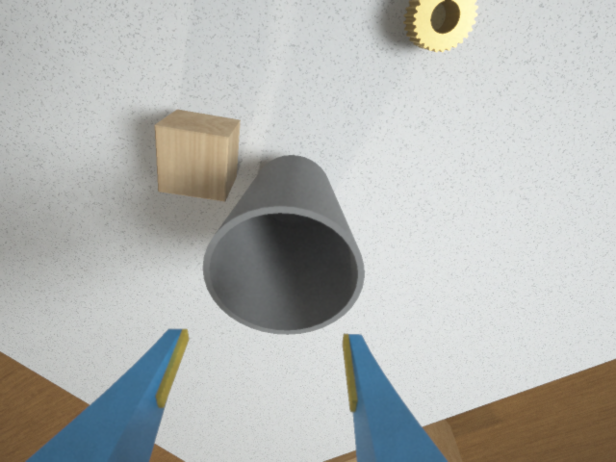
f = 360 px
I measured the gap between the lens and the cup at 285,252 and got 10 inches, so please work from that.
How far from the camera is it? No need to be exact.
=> 10 inches
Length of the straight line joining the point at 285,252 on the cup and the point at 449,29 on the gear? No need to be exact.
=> around 7 inches
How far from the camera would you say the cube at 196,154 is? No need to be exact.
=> around 8 inches
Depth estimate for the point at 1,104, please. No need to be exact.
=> around 9 inches
